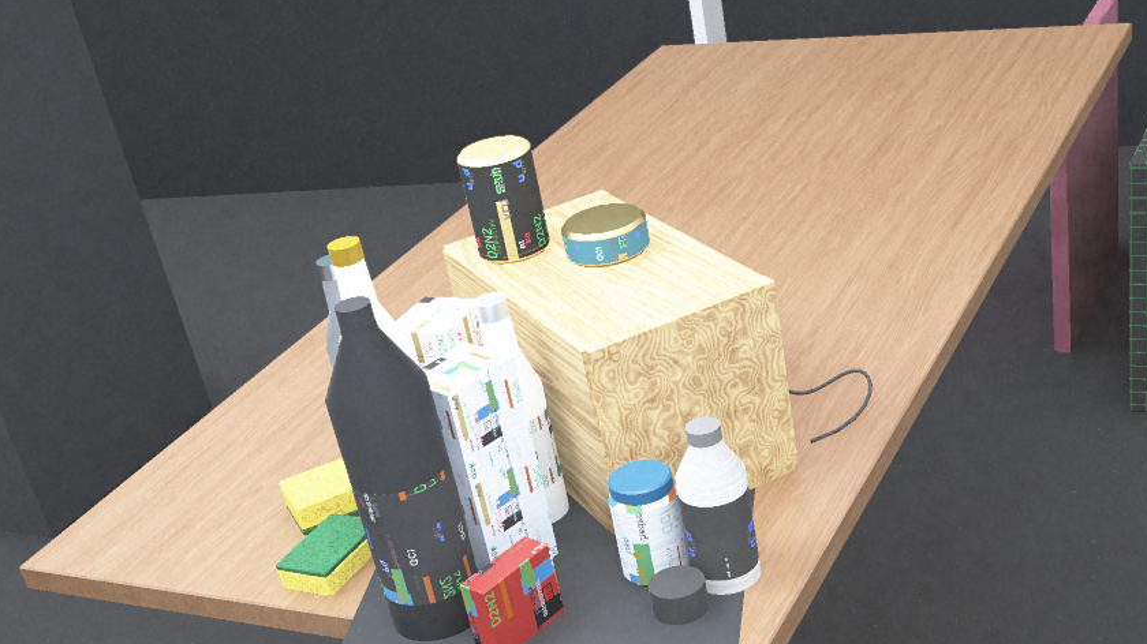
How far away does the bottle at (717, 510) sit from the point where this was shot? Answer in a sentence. Measured from the camera, the bottle at (717, 510) is 1.33 m away.
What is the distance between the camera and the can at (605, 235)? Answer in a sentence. The can at (605, 235) is at a depth of 1.51 m.
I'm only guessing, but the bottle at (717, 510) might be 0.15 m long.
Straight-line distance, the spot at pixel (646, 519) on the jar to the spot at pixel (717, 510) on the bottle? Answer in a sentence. The segment joining the spot at pixel (646, 519) on the jar and the spot at pixel (717, 510) on the bottle has a length of 0.07 m.
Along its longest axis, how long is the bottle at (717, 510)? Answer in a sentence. Along its longest axis, the bottle at (717, 510) measures 0.16 m.
